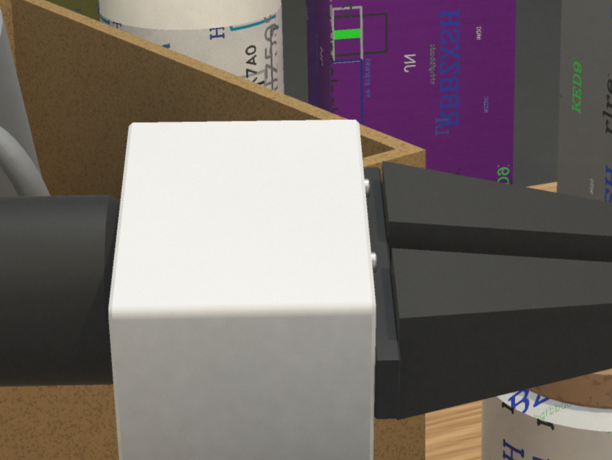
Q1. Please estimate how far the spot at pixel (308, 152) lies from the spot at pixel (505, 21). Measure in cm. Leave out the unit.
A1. 47.4

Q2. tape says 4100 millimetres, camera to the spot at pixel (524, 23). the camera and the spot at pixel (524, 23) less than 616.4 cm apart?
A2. Yes.

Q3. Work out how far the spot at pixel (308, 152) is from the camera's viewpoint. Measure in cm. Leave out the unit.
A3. 49.4

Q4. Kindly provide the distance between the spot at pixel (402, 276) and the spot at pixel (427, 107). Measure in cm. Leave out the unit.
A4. 50.3

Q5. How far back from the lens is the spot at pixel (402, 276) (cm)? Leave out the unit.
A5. 46.3

